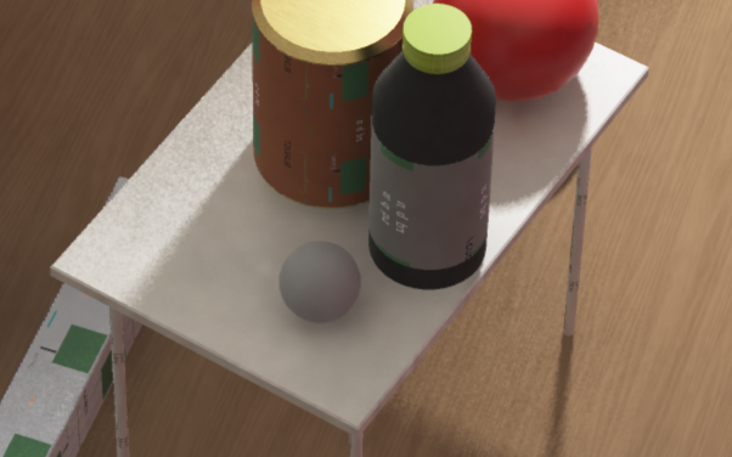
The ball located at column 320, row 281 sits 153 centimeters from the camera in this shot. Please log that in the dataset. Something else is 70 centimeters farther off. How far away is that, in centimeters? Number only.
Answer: 223
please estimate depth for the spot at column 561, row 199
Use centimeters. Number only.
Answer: 182
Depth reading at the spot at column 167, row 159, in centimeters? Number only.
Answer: 161
